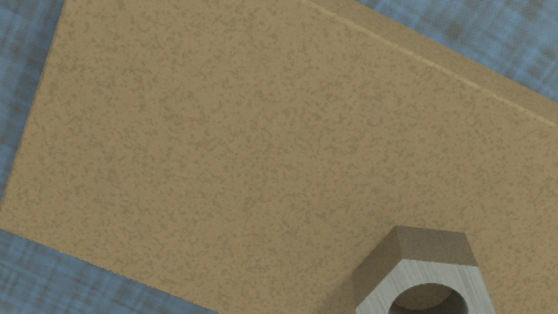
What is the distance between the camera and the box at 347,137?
The camera is 16.2 cm from the box at 347,137.

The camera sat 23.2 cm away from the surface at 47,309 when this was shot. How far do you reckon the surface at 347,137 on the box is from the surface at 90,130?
Straight line: 6.3 cm.

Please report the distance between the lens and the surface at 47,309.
It's 23.2 cm away.

